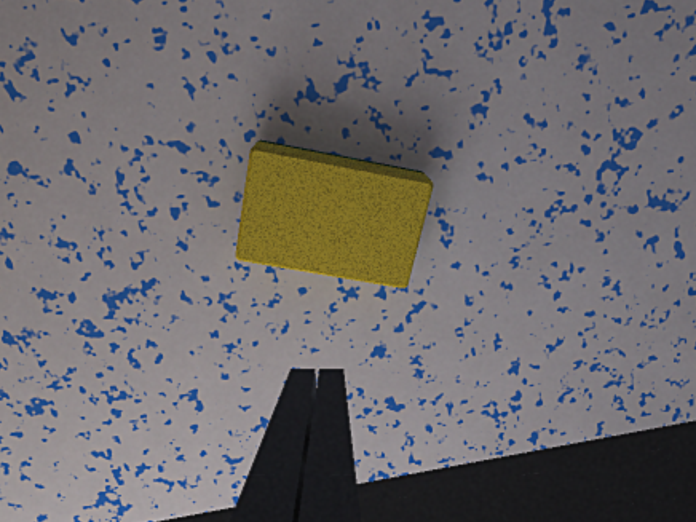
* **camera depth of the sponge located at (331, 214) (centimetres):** 31.3
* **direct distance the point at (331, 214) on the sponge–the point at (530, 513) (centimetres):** 160.5
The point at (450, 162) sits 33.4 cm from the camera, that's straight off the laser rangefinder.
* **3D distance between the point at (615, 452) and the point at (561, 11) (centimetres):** 154.8
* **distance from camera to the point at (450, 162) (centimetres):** 33.4
